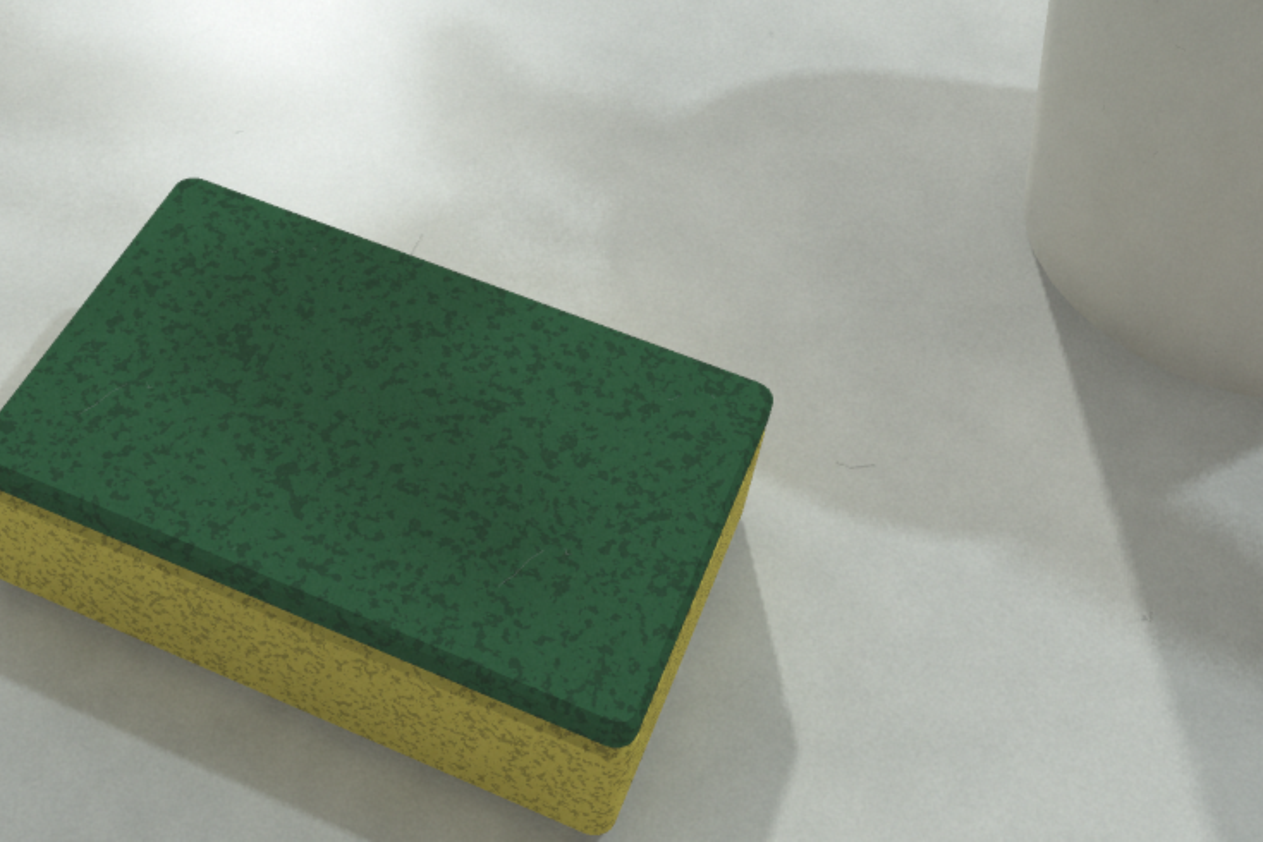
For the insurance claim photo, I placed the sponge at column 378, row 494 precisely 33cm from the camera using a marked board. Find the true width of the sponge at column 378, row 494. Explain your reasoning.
Depth ≈ 33.0 cm (as stated)
Opposite edges: (269, 695), (445, 268)
Apparent span = √((445 − 269)² + (695 − 268)²) = 462 px
Focal length ≈ 2080 px
Physical span = depth × apparent span / focal length = 33.0 × 462 / 2080 = 7.3 cm
